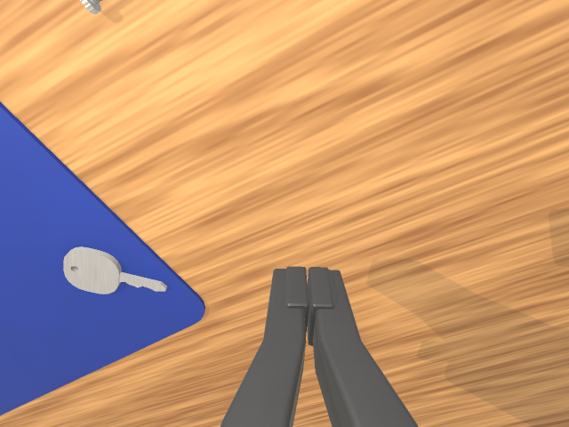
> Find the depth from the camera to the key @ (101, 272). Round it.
The depth is 17 cm.
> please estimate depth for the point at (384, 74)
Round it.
Around 12 cm.
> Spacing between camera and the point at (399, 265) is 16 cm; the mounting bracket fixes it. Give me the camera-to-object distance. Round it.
Using the given value, 16 cm.
